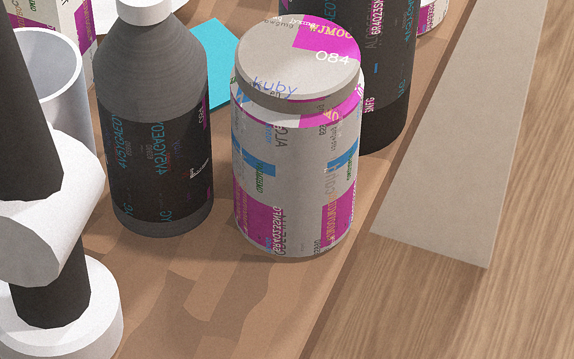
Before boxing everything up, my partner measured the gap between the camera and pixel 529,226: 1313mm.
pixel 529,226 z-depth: 1313mm
